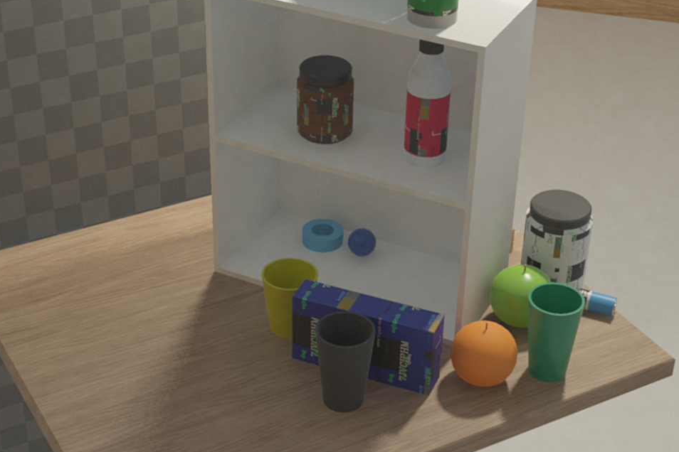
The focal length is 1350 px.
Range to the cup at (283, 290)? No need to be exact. approx. 1.7 m
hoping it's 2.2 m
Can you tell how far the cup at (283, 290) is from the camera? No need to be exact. approx. 1.7 m
